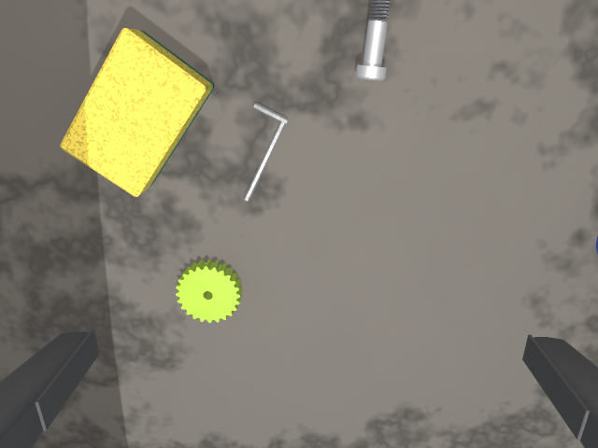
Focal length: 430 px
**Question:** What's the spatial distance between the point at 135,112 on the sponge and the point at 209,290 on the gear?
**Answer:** 139 millimeters or so.

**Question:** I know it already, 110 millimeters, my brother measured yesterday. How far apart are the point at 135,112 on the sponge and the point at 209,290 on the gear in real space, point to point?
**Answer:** The stated value is 110 millimeters.

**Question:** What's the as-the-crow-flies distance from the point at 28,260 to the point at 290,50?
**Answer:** Straight line: 202 millimeters.

